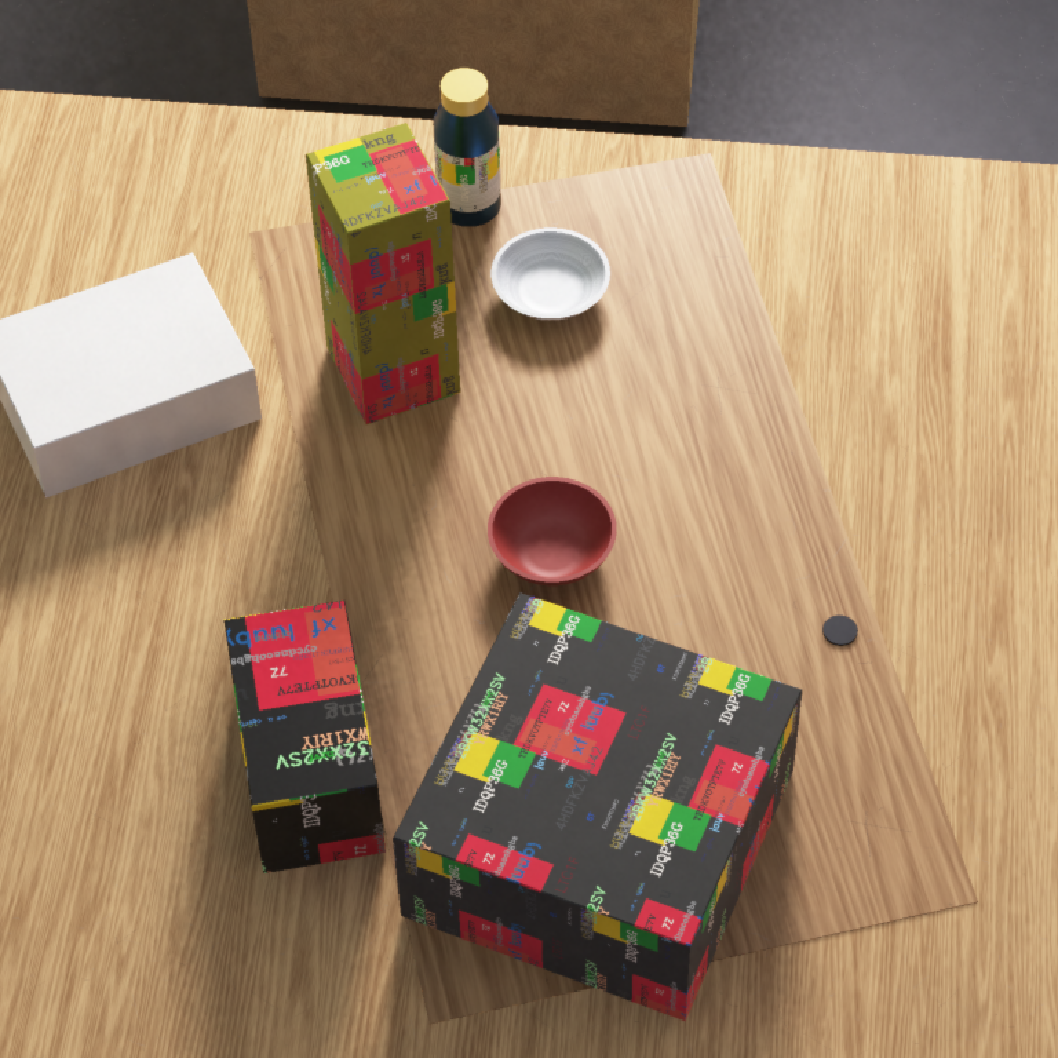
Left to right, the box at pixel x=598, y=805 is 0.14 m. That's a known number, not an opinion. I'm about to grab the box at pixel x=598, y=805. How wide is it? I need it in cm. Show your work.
Real span = 14.0 cm (from the question)
No estimate is needed, so the answer is 14.0 cm.
